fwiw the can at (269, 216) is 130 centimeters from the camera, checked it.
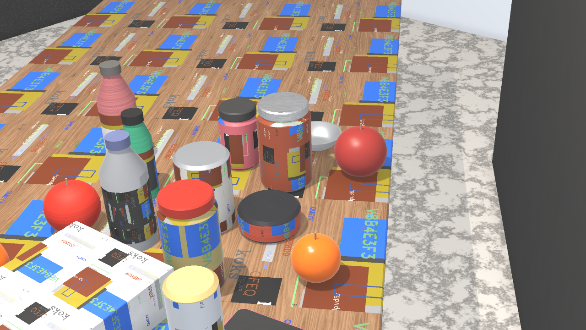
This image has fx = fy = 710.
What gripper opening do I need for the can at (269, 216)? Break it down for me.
Depth = 130.0 cm (from the question)
Endpoints: (237, 216), (301, 216)
Span in pixels = 301 - 237 = 64 px
True span = depth * span in pixels / focal length = 130.0 * 64 / 710 = 11.7 cm
